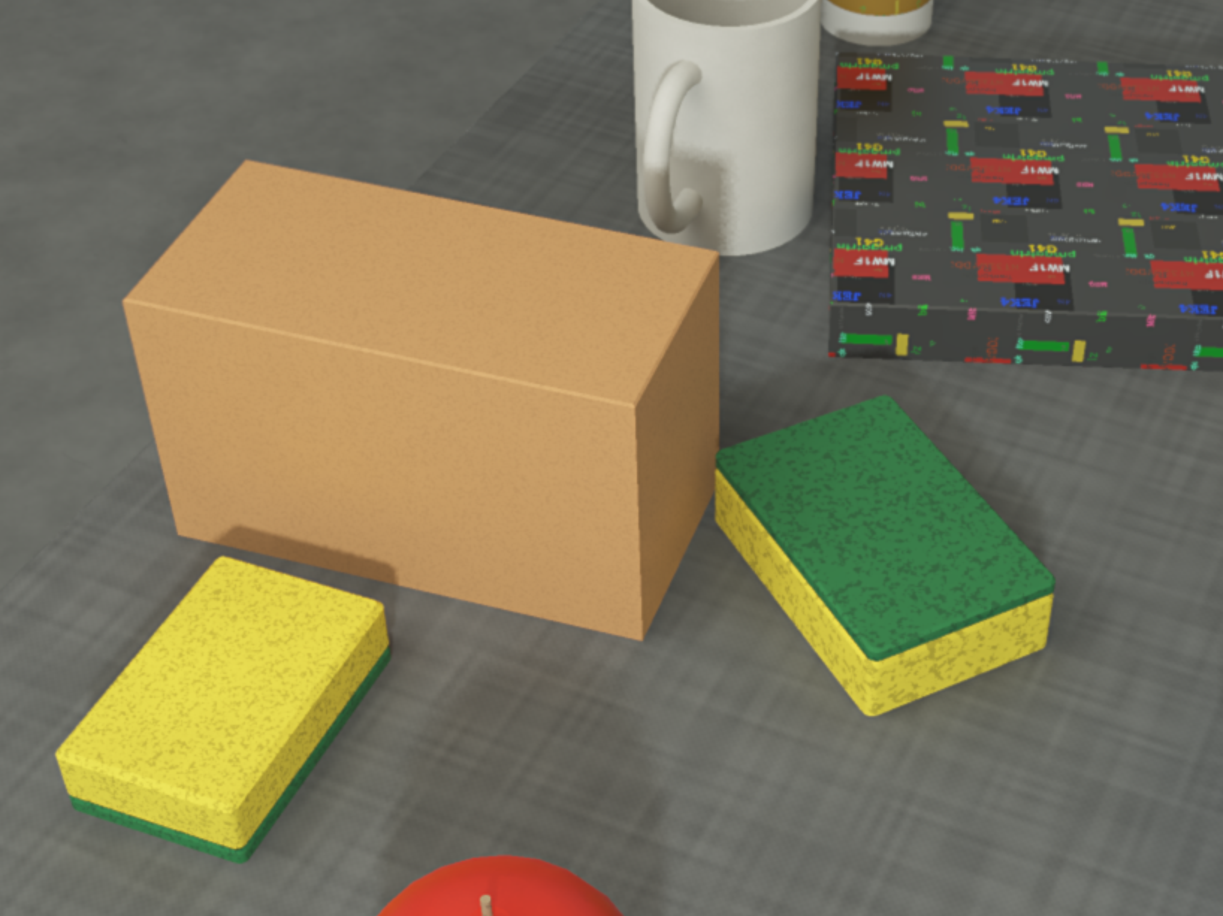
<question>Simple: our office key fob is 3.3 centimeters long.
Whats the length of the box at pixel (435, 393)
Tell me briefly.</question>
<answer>18.9 centimeters end to end.</answer>
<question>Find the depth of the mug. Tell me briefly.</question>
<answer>Looks like 79.8 centimeters.</answer>
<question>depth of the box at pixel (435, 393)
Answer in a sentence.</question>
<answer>It's 63.9 centimeters away.</answer>
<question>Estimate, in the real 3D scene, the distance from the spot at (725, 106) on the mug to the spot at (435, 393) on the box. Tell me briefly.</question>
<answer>Just about 21.5 centimeters.</answer>
